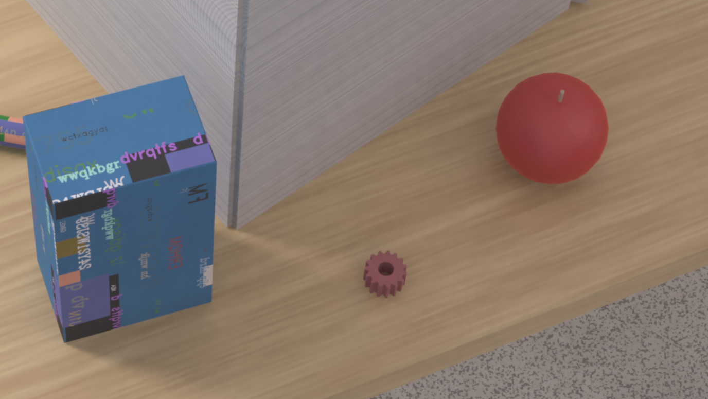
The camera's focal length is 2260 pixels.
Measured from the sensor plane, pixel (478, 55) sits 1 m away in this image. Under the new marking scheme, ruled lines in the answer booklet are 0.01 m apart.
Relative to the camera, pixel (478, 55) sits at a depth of 1 m.
